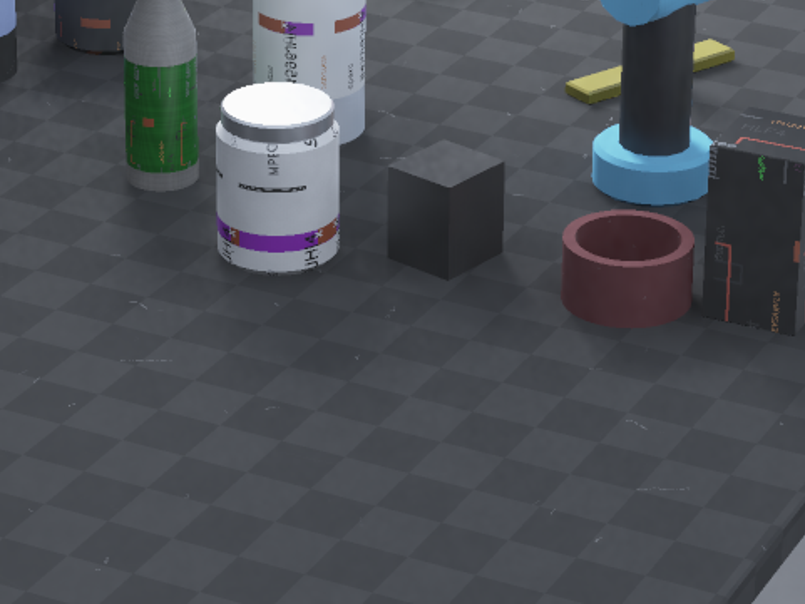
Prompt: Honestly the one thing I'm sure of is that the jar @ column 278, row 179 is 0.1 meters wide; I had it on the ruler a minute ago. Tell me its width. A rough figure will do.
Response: 0.1 meters wide.

